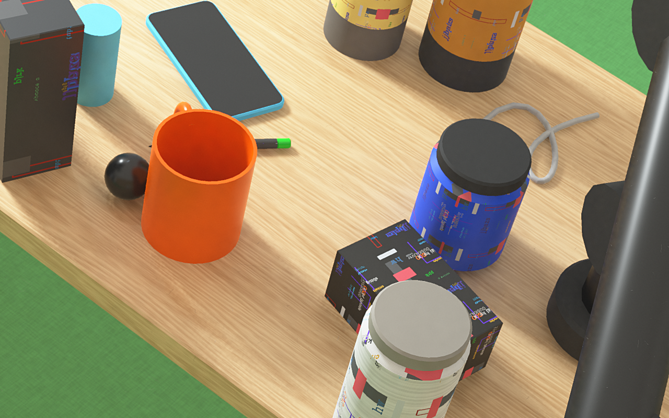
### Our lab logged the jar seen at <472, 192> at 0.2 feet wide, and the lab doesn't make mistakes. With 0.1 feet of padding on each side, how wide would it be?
Going by the figure you gave, it's 0.4 feet.

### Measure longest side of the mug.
The overall length of the mug works out to 0.3 feet.

